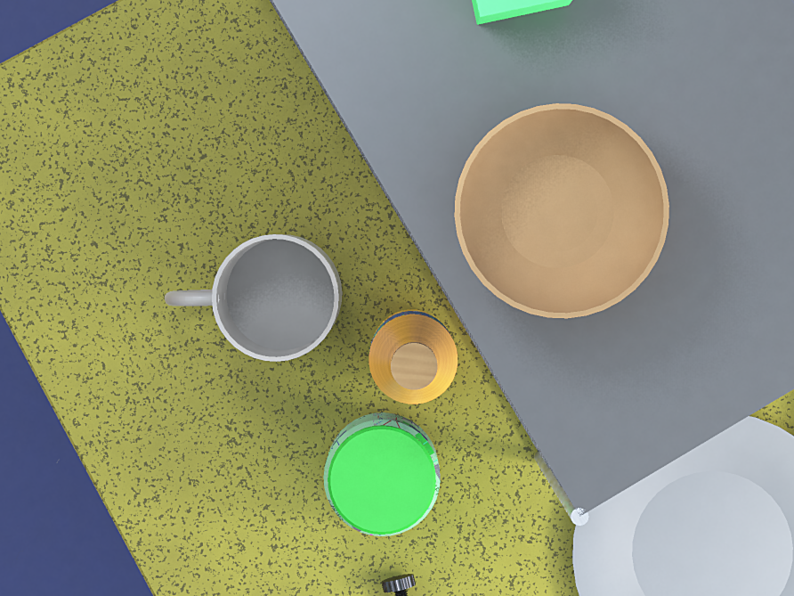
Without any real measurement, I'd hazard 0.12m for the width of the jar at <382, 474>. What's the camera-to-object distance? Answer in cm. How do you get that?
True size ≈ 7.9 cm
Endpoints: (324, 474), (439, 474)
Size in the image = 439 − 324 = 115 px
Focal length ≈ 2700 px
Distance = focal length × true size / size in the image = 2700 × 7.9 / 115 = 185.5 cm
